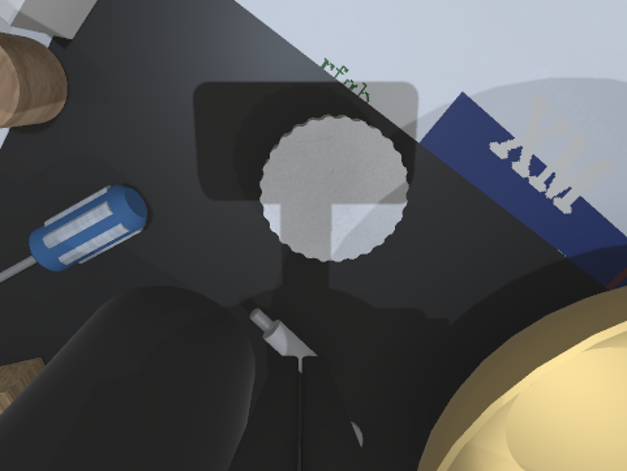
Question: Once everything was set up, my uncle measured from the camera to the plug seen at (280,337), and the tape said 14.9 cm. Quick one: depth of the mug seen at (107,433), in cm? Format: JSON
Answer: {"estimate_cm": 8.8}

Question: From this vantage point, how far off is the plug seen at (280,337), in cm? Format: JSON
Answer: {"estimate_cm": 14.9}

